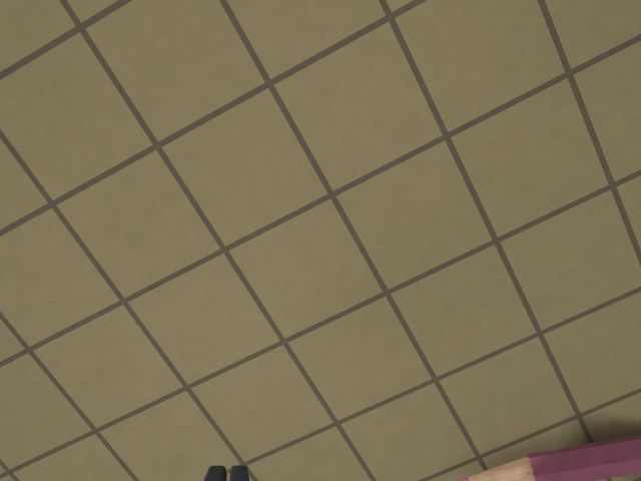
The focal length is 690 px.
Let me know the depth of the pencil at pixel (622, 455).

5.5 inches

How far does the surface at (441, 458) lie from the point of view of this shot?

5.8 inches

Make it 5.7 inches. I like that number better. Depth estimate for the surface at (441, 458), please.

5.8 inches

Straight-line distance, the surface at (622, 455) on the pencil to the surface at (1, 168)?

5.2 inches

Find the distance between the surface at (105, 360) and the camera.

5.4 inches

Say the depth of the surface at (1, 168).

4.7 inches

